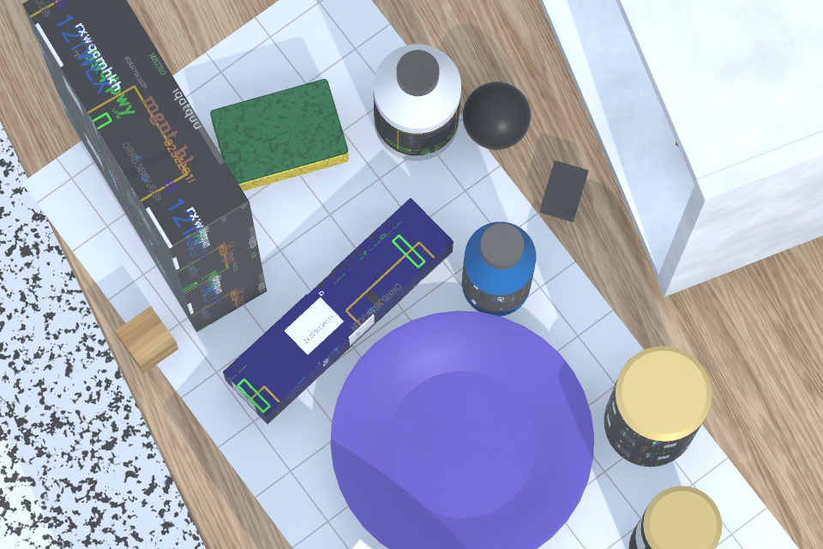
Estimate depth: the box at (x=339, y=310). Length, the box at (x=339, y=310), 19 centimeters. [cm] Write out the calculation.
True size: about 19.0 cm (as stated)
Endpoints: (244, 399), (434, 221)
Apparent size = sqrt((434 - 244)^2 + (399 - 221)^2) = 260 px
Focal length: about 2980 px
Distance from the camera = focal length * true size / apparent size = 2980 * 19.0 / 260 = 217.8 cm
